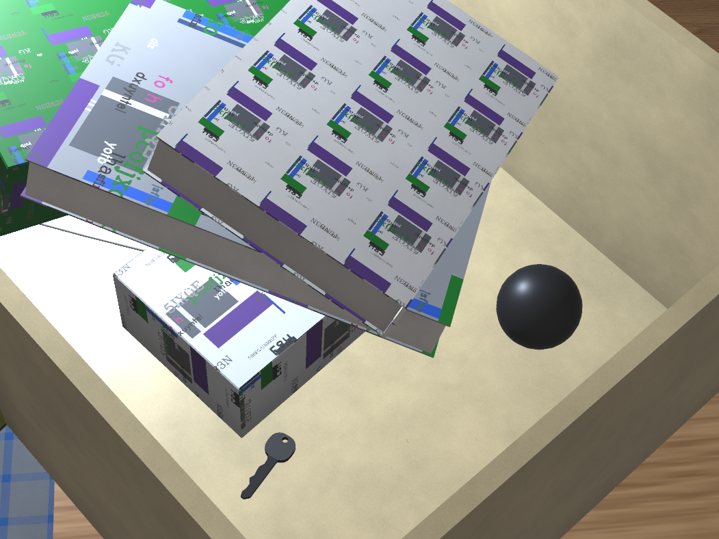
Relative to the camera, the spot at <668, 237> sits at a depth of 872 mm.
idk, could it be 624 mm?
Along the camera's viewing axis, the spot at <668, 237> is 872 mm out.
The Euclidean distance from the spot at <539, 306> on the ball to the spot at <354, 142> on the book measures 205 mm.
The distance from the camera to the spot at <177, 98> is 747 mm.
